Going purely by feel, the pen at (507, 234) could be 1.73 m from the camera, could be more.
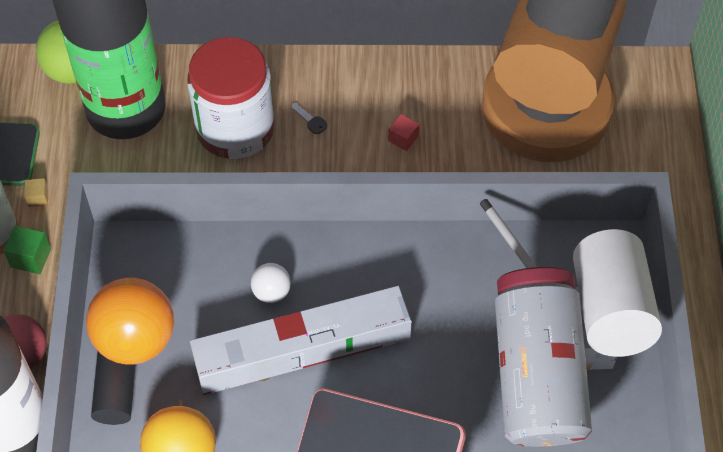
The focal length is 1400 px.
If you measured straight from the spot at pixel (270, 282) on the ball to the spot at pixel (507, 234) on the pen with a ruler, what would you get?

~0.24 m

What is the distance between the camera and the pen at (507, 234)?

~1.38 m

